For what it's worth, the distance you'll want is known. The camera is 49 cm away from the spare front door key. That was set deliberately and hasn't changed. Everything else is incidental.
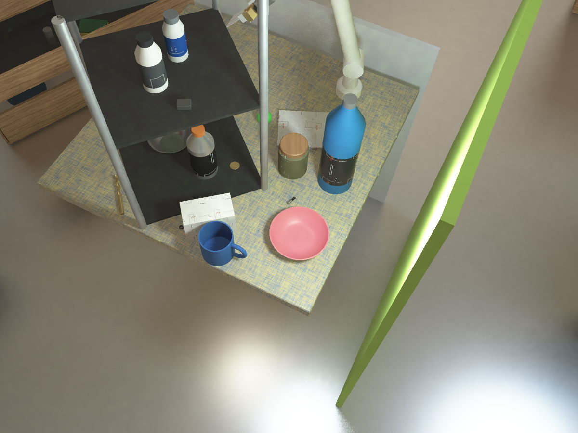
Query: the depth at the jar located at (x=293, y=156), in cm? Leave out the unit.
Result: 134.1
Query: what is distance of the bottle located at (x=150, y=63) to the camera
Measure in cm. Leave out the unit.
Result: 107.1
